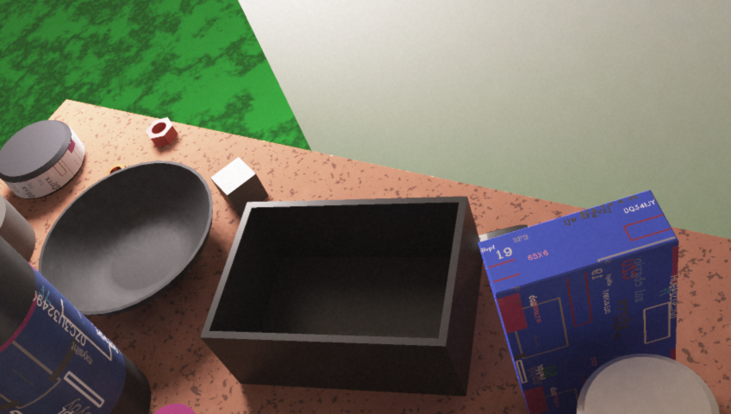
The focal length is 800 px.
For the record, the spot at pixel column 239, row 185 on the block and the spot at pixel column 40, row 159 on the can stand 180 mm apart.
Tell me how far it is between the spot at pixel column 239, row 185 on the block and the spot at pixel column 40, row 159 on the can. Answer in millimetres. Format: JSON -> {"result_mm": 180}
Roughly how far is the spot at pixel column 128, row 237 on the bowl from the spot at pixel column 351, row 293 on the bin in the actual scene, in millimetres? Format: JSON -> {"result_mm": 180}
